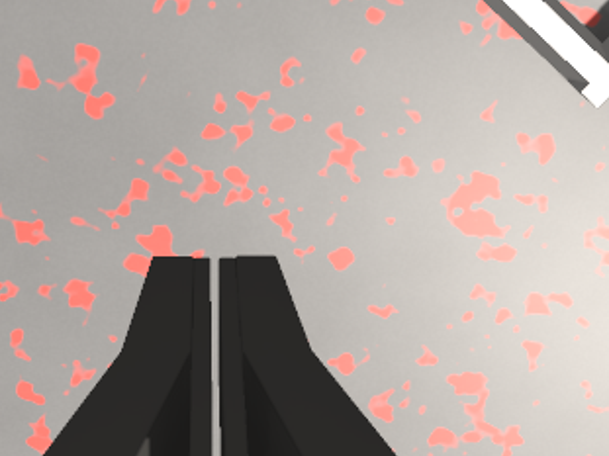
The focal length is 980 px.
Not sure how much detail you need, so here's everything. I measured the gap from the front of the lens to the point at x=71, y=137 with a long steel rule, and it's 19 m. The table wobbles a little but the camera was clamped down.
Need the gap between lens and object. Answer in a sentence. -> It looks closer to 18.6cm, so I'd double-check that 19 m.
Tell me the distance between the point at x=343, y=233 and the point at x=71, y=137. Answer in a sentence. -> I get 5.8cm.
